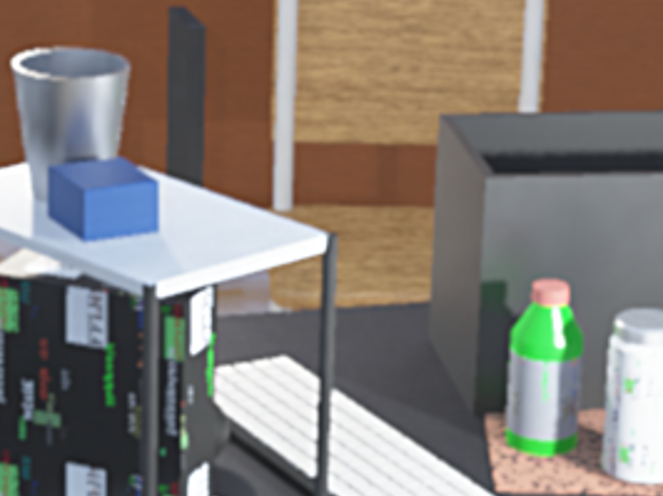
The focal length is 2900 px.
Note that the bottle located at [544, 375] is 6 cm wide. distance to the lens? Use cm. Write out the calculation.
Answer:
Physical size ≈ 6.0 cm, as given
Edges: (512, 365), (579, 370)
Size in pixels = sqrt((579 - 512)^2 + (370 - 365)^2) = 67 px
Distance from the camera = focal length * physical size / size in pixels = 2900 * 6.0 / 67 = 259.7 cm
